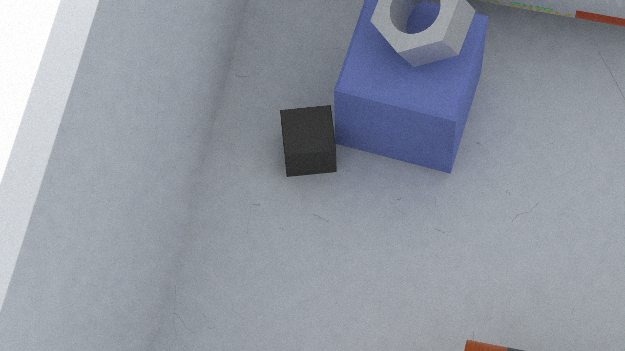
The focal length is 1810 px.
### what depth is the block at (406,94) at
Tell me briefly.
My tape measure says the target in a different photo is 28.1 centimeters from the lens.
It's 69.6 centimeters away.

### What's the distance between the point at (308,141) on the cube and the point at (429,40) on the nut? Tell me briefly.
They're about 7.1 centimeters apart.

